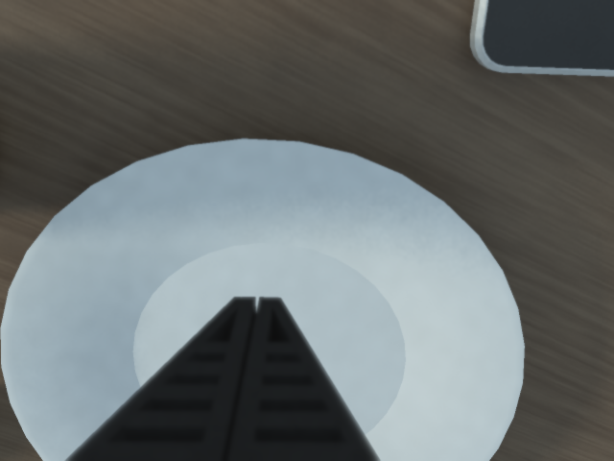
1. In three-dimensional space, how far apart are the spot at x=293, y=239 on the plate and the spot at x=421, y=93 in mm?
64mm
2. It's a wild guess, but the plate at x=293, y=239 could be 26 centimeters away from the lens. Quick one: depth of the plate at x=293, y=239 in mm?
175mm
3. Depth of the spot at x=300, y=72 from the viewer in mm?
158mm
